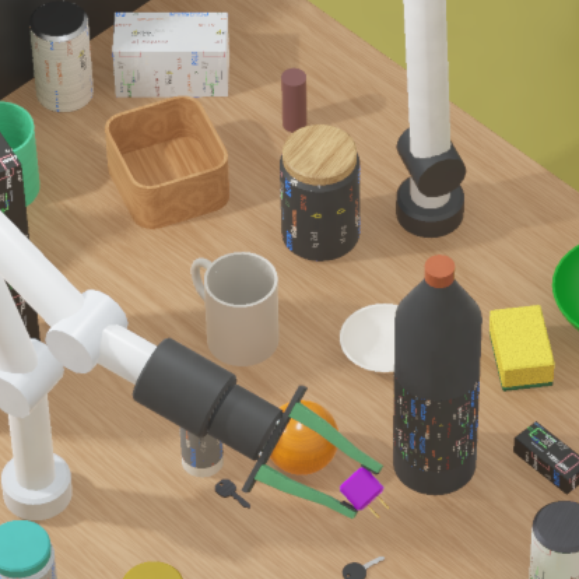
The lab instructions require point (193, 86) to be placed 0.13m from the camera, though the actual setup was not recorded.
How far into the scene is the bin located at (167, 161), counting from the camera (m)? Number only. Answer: 3.96
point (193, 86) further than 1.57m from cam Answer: Yep.
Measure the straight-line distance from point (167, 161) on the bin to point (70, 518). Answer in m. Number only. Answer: 0.51
